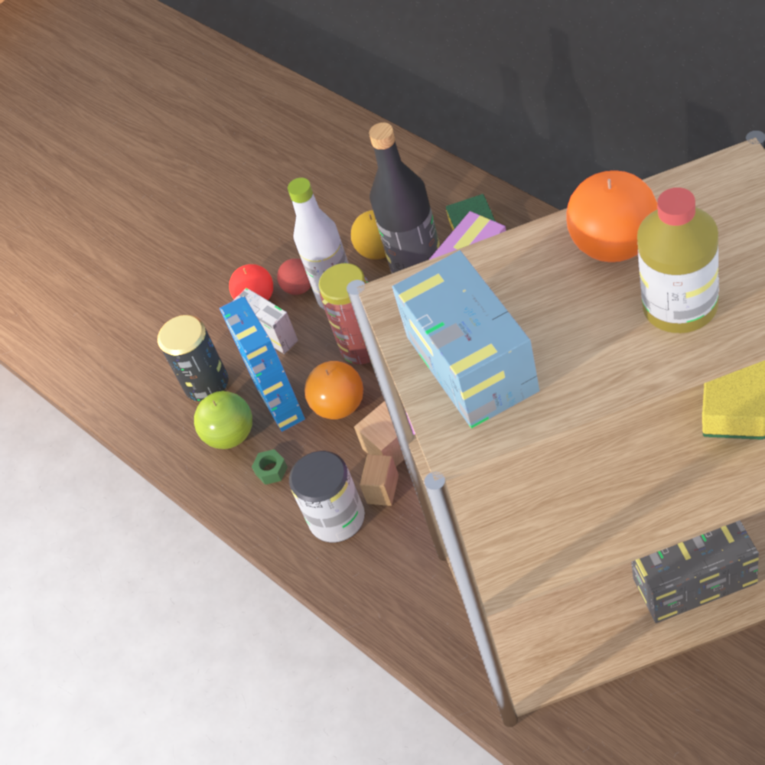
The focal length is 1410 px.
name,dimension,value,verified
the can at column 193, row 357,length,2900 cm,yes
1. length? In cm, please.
I think there's been a mix-up: it looks like 12 cm, not 2900 cm.
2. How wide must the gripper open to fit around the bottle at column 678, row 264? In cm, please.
about 6.4 cm
